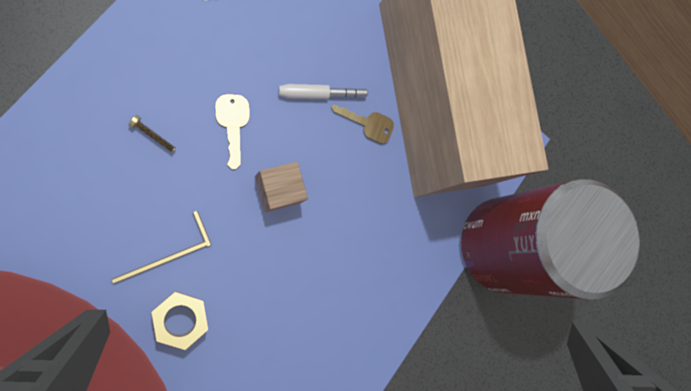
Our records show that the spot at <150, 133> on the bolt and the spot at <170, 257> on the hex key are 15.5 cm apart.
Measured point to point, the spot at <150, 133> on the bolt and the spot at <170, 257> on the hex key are 15.5 cm apart.
